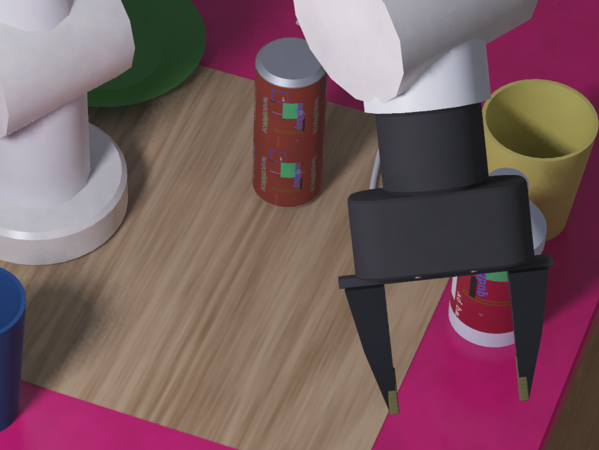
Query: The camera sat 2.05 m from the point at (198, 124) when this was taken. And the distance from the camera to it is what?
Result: 2.05 m.
